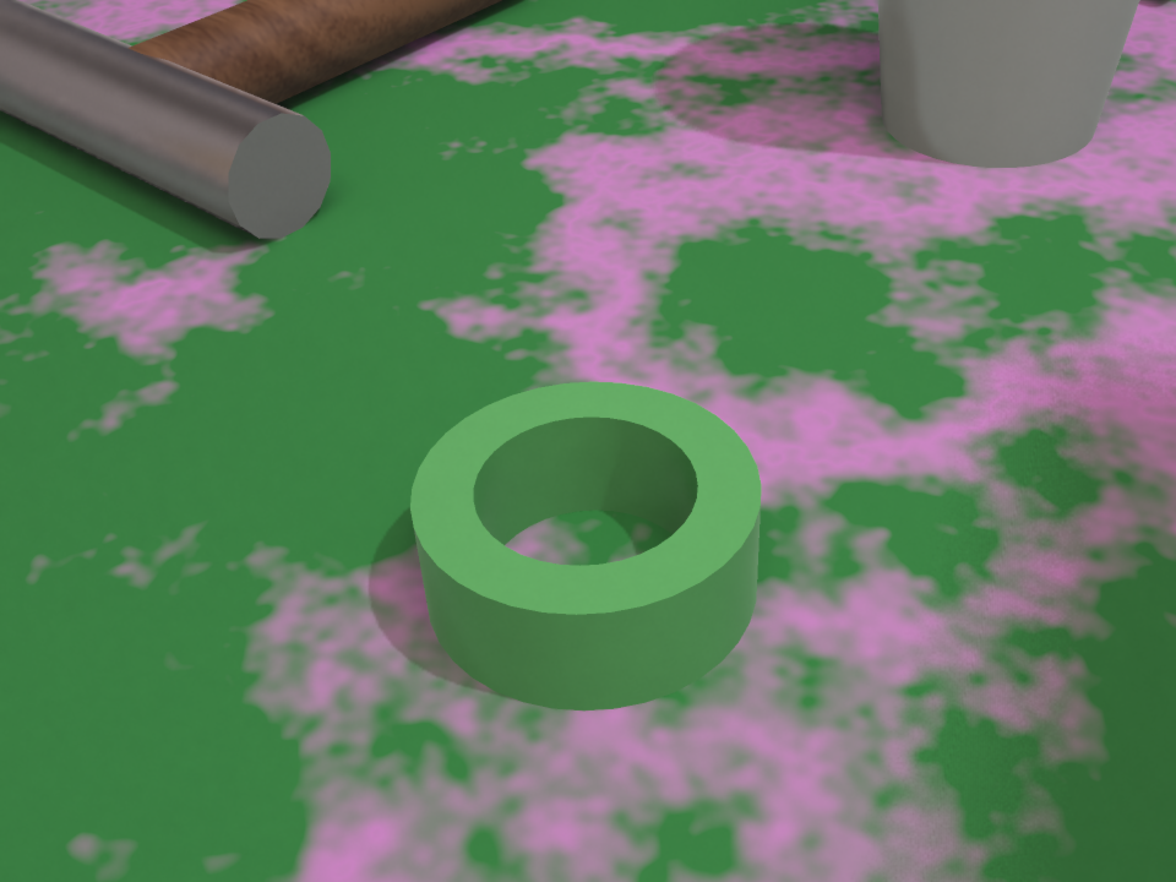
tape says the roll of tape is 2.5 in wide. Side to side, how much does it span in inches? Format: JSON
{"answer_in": 2.5}
